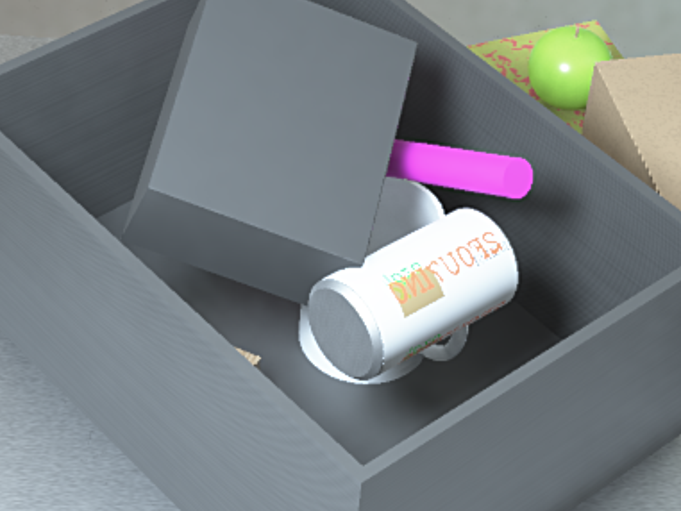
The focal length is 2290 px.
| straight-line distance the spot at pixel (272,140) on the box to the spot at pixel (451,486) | 0.24 meters |
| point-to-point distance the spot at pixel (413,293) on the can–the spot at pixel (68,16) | 1.7 meters |
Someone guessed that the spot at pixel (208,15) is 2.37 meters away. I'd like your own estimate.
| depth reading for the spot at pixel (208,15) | 1.41 meters |
